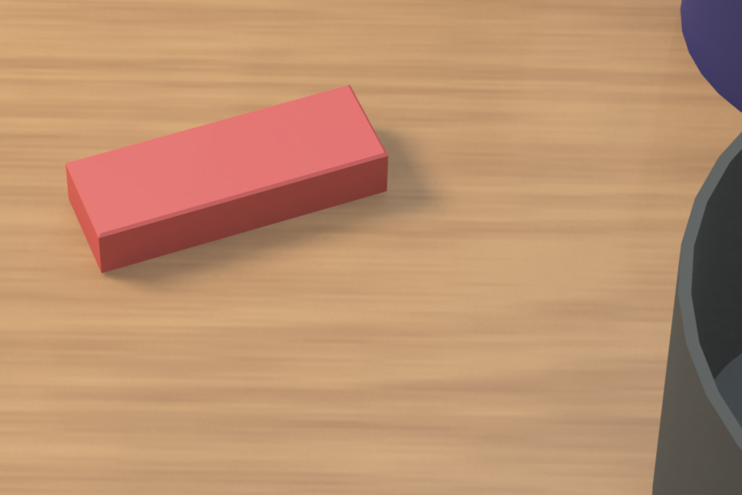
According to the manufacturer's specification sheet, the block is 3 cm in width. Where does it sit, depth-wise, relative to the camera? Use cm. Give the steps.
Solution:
Physical span = 3.0 cm, as given
Endpoints: (212, 122), (244, 231)
Apparent span = √((244 - 212)² + (231 - 122)²) = 114 px
Focal length ≈ 2880 px
Distance = focal length · physical span / apparent span = 2880 · 3.0 / 114 = 75.8 cm
